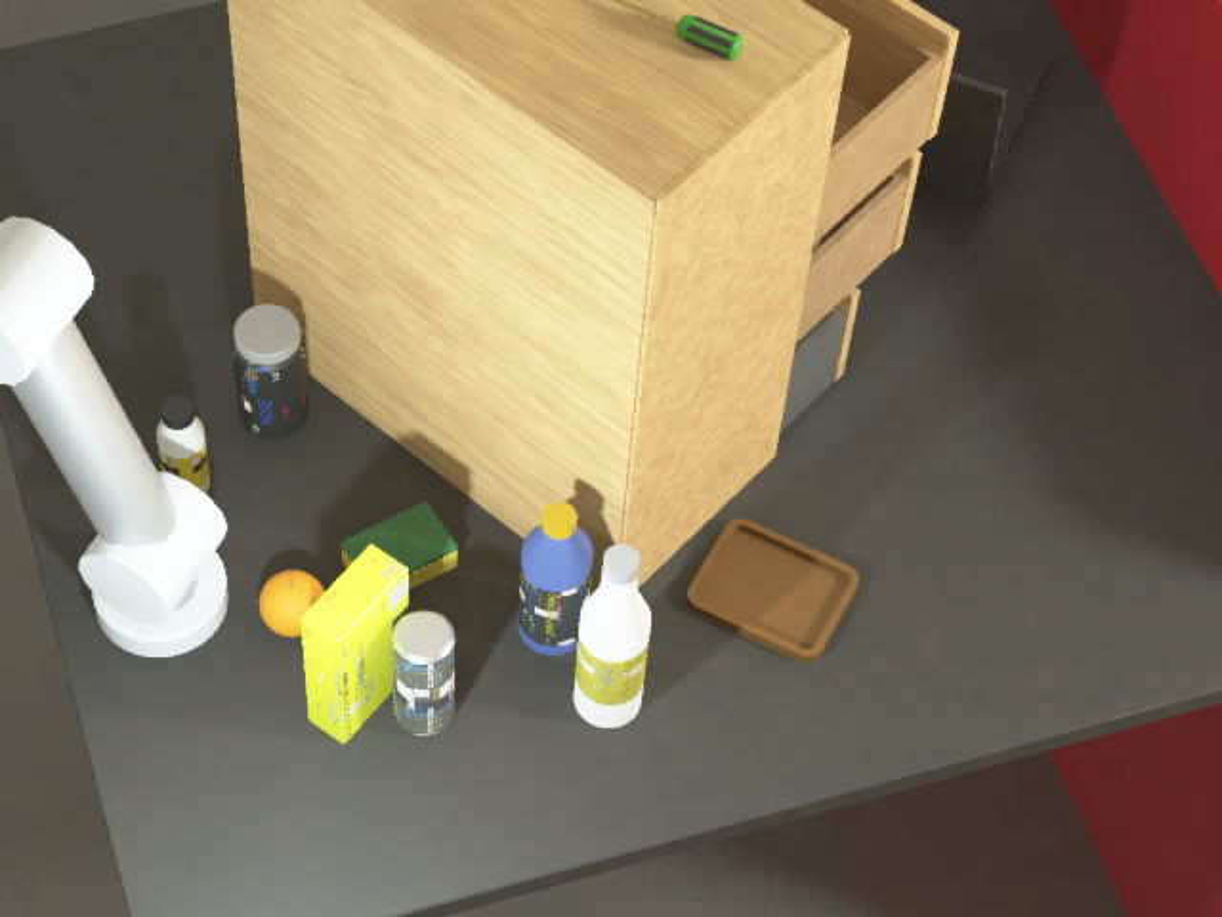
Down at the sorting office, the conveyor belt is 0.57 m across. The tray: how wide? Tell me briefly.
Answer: Approximately 0.14 m.
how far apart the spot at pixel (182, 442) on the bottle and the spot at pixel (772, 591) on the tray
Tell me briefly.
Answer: About 0.55 m, straight-line.
